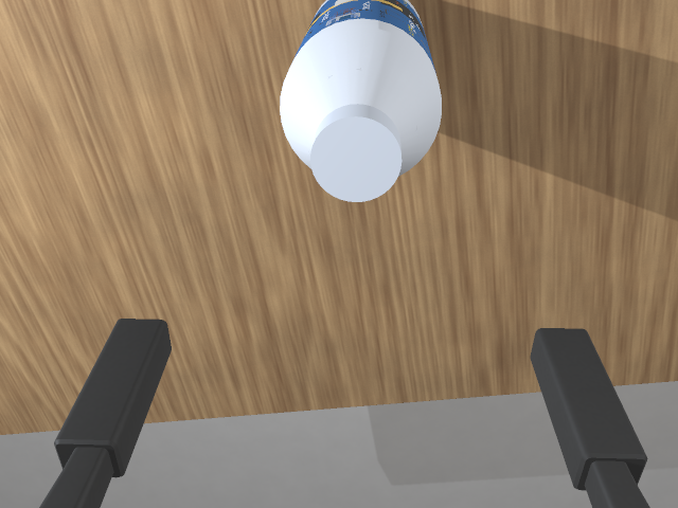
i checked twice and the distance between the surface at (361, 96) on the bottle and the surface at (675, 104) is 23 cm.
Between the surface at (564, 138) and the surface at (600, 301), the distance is 12.2 cm.
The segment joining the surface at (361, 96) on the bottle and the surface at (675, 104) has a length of 23 cm.
